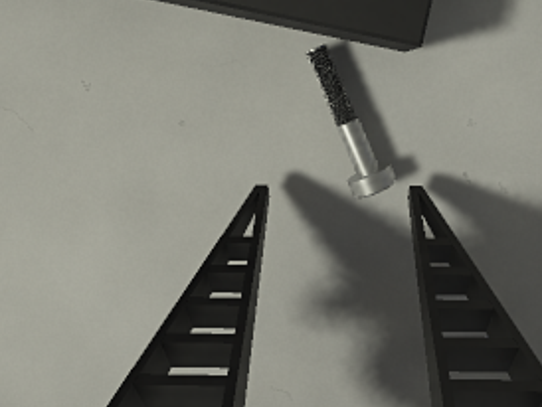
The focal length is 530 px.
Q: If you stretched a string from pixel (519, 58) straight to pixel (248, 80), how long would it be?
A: roughly 6.8 cm
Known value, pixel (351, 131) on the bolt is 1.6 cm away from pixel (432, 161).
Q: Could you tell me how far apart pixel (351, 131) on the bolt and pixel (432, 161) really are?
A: It comes to 1.6 cm.
